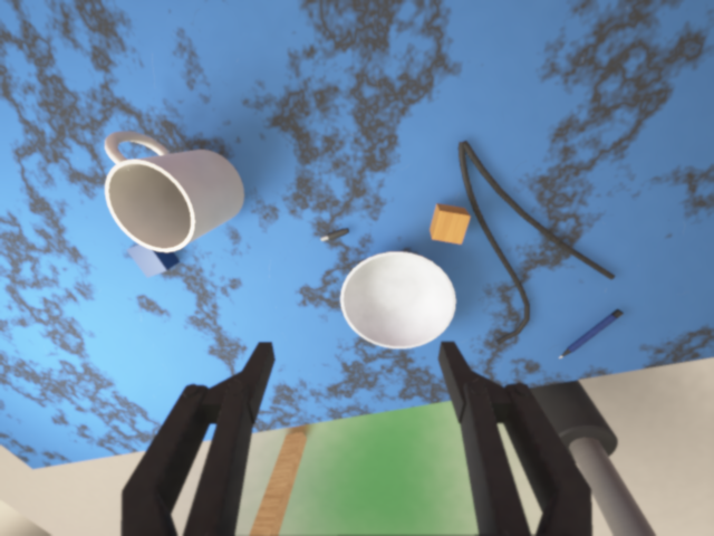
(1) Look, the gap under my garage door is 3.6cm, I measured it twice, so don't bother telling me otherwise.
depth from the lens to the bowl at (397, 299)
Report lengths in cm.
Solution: 40.1cm
